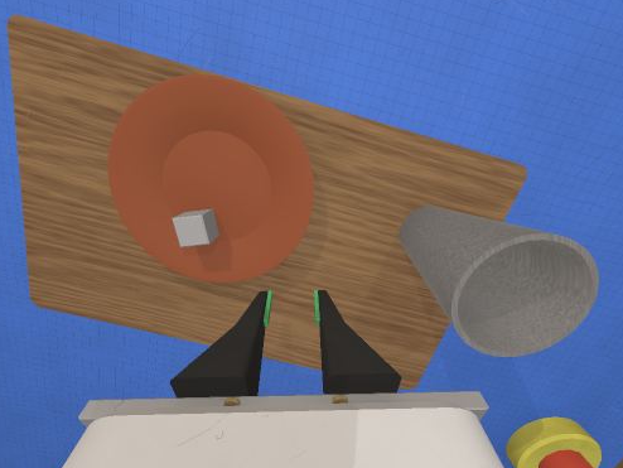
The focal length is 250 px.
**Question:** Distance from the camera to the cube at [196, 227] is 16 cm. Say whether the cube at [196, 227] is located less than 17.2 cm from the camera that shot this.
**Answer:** yes

